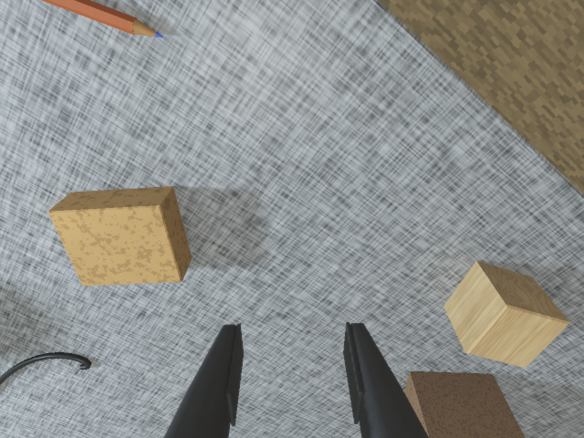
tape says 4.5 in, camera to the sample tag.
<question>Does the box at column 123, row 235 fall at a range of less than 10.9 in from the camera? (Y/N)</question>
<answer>Y</answer>
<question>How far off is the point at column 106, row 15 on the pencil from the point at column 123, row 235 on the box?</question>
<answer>4.6 in</answer>
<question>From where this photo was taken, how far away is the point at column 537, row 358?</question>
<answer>12.1 in</answer>
